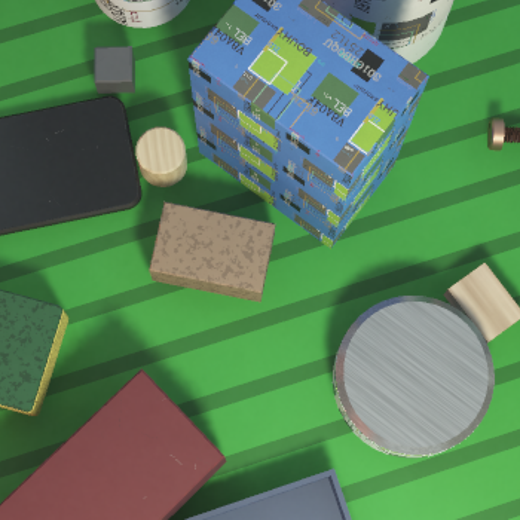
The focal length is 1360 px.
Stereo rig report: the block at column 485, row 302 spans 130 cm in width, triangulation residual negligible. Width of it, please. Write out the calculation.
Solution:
130 cm can't be right, so I'll go by the picture.
Distance from the camera: about 75.2 cm
Edge pixels: (469, 315), (504, 288)
Size in pixels = sqrt((504 - 469)^2 + (315 - 288)^2) = 44 px
Physical size = distance from the camera * size in pixels / focal length = 75.2 * 44 / 1360 = 2.4 cm
